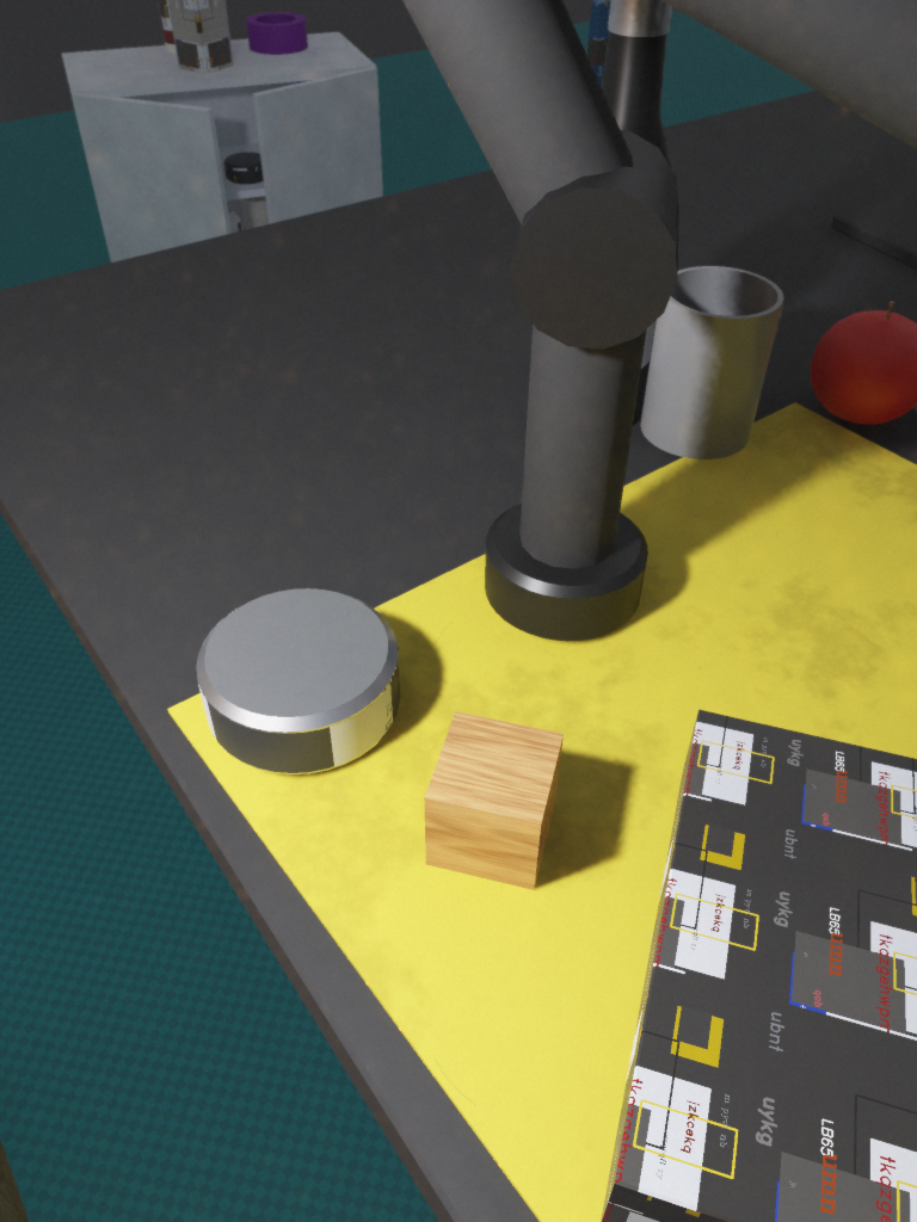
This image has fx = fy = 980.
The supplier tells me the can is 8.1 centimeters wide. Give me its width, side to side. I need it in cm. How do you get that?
True span = 8.1 cm (your figure)
Answer: 8.1 cm
